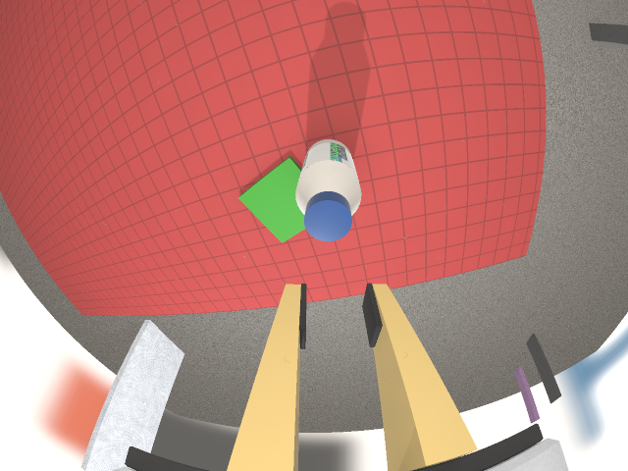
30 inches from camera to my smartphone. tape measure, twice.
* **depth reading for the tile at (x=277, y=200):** 11 inches
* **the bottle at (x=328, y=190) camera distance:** 6 inches
